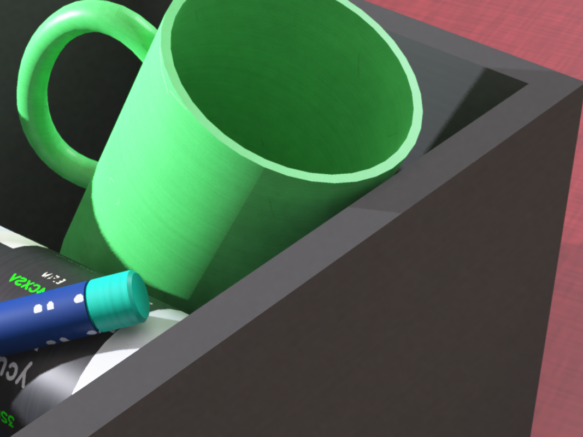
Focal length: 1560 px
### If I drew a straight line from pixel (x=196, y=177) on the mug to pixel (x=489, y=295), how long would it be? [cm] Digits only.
11.6

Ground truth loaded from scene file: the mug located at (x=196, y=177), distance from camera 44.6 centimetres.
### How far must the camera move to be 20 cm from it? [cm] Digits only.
24.6

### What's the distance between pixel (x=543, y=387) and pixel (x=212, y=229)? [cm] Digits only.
23.4

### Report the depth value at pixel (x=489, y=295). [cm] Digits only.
50.8

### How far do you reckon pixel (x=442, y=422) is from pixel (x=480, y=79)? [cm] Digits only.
11.4

